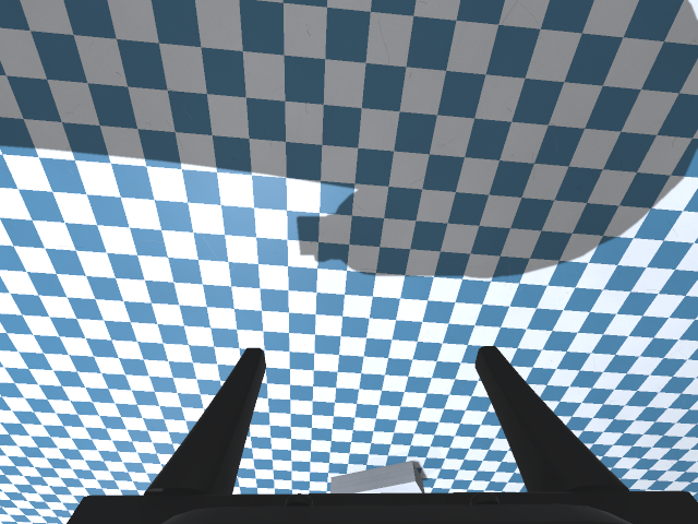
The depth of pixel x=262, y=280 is 171 millimetres.
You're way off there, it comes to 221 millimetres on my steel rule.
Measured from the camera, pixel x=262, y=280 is 221 millimetres away.
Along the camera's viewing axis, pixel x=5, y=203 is 194 millimetres out.
